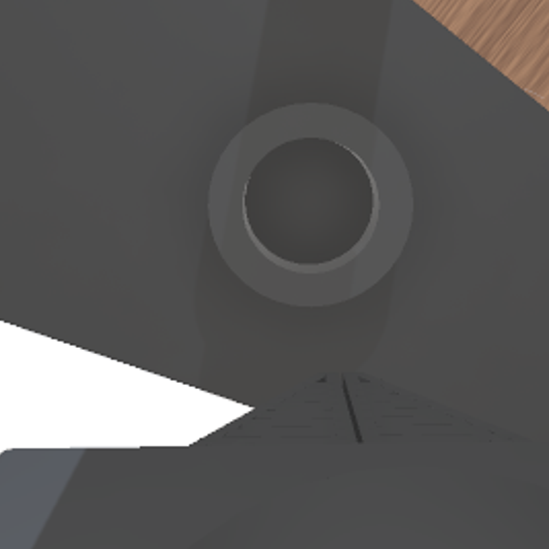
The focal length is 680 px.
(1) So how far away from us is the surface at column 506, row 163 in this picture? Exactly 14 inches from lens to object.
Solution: 14 inches
